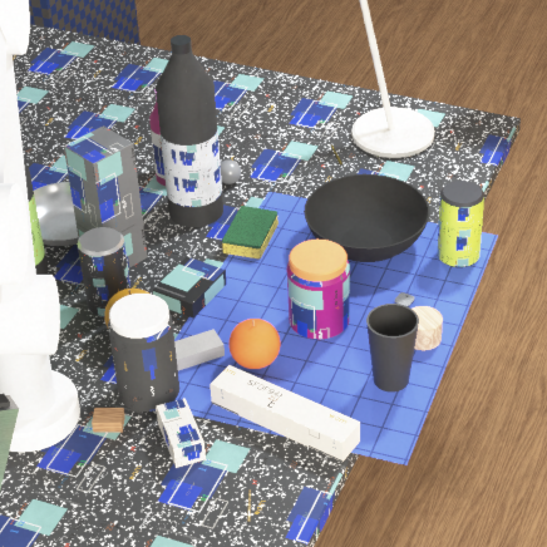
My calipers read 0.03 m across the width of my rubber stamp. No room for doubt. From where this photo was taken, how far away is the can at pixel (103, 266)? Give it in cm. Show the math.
True span ~ 6.2 cm
Endpoints: (83, 275), (127, 268)
Span in pixels = sqrt((127 - 83)**2 + (275 - 268)**2) = 45 px
Focal length ~ 1370 px
Depth = focal length * true span / span in pixels = 1370 * 6.2 / 45 = 188.8 cm
